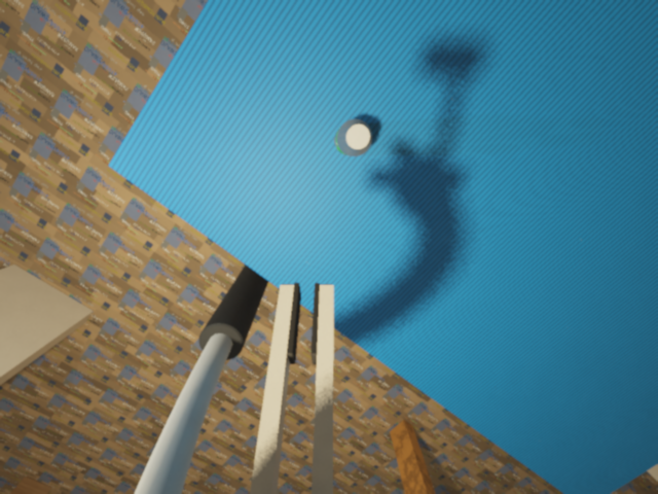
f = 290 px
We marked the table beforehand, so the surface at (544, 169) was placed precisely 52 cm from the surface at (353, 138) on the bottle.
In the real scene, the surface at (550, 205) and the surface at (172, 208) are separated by 94.1 cm, point to point.
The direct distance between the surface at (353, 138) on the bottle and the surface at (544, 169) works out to 52 cm.
